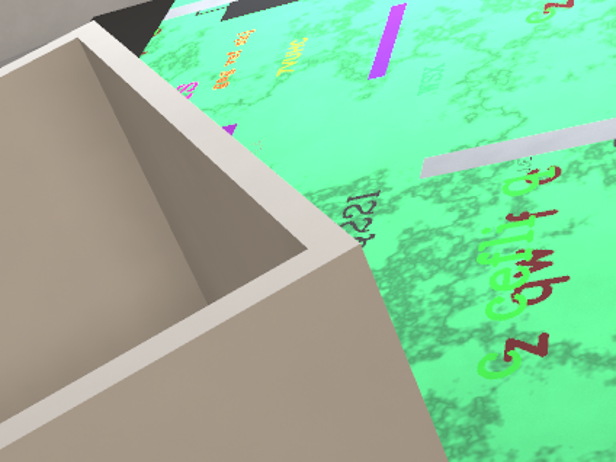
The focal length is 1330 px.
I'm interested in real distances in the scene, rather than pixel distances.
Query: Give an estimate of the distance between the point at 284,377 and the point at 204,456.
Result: approximately 3.3 cm
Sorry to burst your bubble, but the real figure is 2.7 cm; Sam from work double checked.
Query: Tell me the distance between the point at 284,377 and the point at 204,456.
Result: 2.7 cm
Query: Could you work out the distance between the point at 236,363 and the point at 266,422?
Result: approximately 1.9 cm
